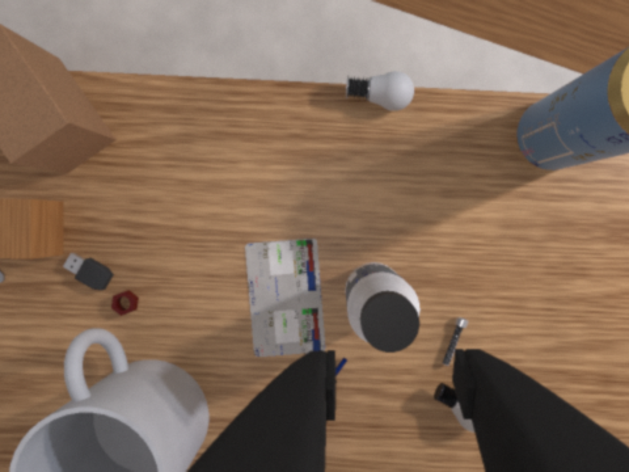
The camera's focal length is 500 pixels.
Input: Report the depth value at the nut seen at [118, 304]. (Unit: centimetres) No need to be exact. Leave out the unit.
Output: 38
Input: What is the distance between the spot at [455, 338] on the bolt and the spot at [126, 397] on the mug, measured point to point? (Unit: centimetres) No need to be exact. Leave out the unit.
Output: 23
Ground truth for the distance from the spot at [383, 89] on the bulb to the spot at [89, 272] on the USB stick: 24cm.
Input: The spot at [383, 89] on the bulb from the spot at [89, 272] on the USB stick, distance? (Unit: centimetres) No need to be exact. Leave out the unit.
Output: 24
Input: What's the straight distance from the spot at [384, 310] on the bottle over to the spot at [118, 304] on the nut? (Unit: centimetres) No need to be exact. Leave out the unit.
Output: 21
